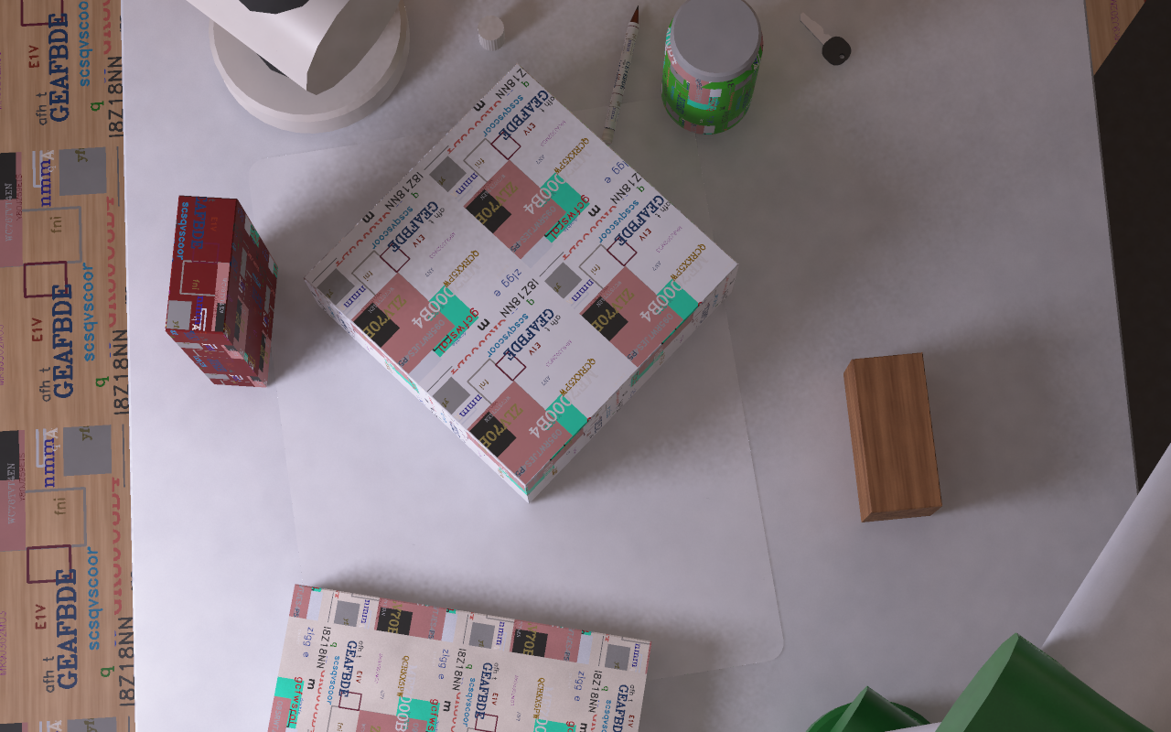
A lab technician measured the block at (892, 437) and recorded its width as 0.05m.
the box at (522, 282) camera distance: 1.36m
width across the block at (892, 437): 0.05m
